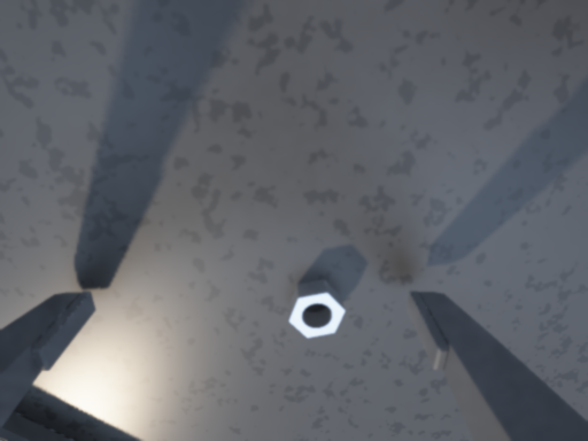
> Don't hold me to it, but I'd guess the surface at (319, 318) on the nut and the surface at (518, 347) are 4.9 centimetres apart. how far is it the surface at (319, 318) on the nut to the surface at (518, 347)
6.4 centimetres
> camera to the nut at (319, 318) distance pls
9.9 centimetres
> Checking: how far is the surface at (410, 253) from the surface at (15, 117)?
9.8 centimetres
